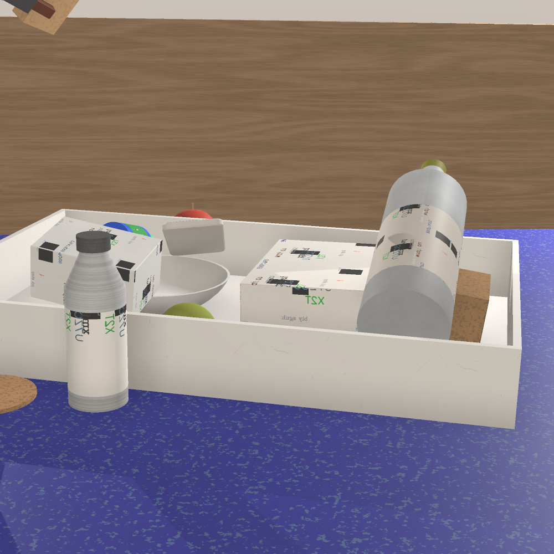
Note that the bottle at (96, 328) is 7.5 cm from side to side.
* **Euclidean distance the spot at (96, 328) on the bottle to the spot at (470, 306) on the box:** 52.8 cm
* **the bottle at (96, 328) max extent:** 22.6 cm
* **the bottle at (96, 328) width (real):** 7.5 cm
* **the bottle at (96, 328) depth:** 125.2 cm
